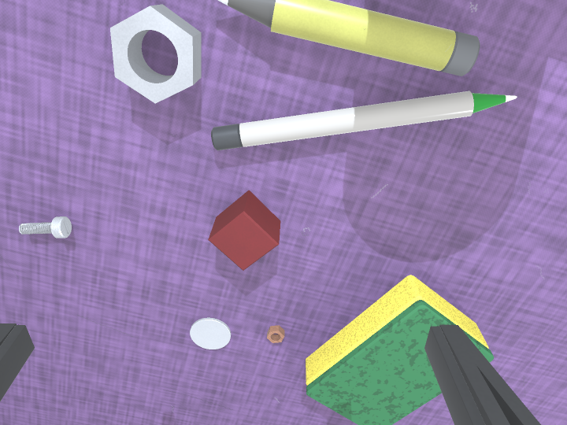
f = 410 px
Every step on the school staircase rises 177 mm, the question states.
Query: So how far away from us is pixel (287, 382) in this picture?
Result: 279 mm.
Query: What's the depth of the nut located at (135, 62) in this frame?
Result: 171 mm.
